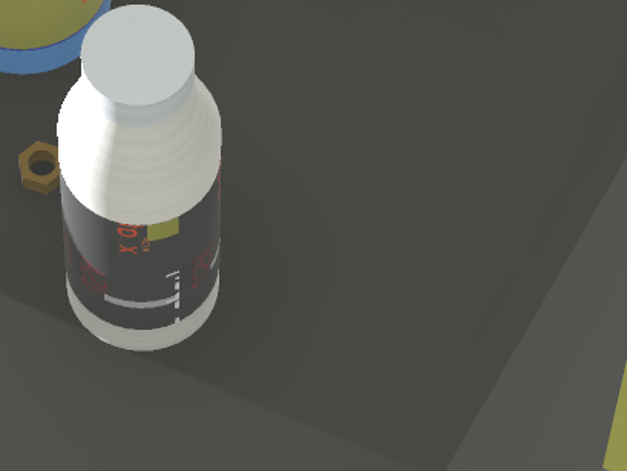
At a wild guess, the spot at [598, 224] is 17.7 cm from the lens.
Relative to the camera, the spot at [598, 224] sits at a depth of 132 cm.
